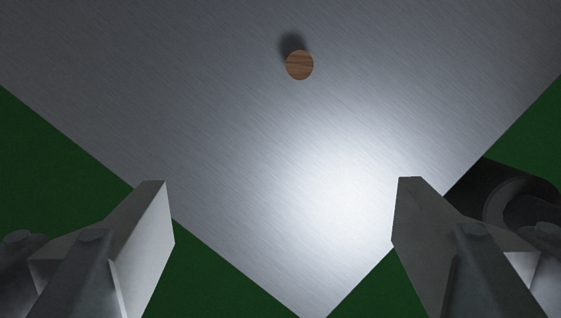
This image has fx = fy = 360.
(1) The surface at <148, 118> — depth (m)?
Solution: 0.437 metres.
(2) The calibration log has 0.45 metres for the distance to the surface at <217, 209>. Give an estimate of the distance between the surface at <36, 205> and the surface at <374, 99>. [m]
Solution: 1.193 metres.
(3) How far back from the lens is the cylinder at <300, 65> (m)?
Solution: 0.375 metres.
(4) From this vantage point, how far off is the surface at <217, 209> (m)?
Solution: 0.45 metres.
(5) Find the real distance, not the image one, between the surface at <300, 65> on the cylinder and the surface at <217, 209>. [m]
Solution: 0.204 metres.
